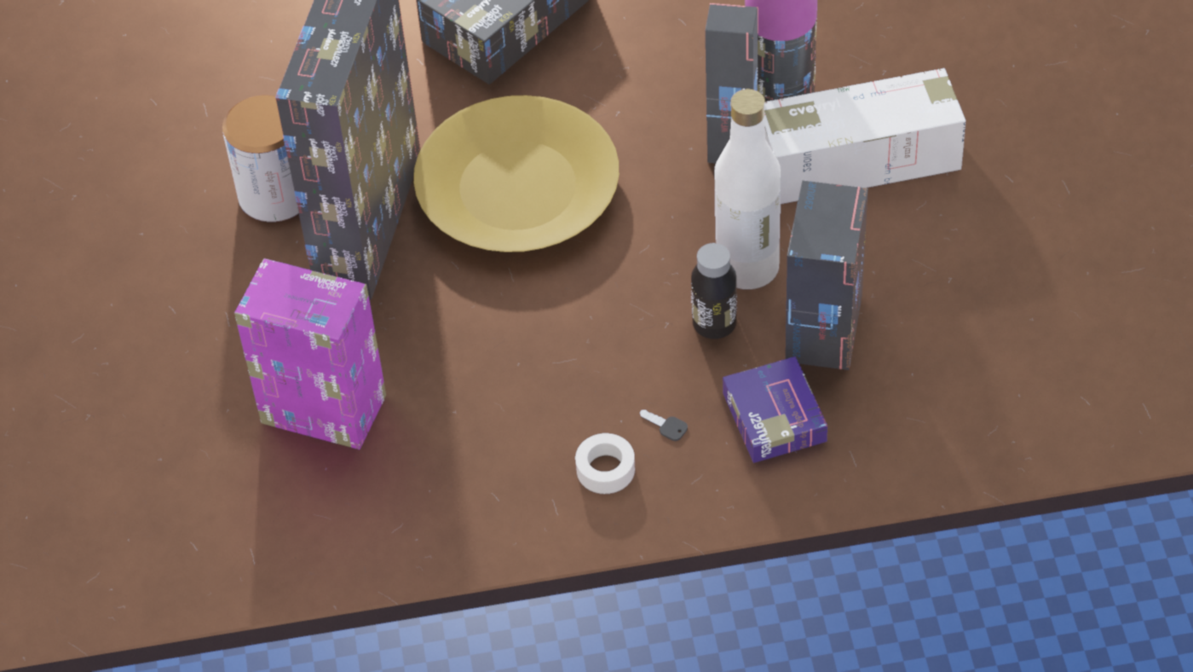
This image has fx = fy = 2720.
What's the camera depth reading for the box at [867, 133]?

About 8.5 feet

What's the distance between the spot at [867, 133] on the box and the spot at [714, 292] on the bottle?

About 0.8 feet

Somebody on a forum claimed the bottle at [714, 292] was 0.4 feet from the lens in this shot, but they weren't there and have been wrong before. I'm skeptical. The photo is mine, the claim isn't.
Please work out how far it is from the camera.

About 8.2 feet

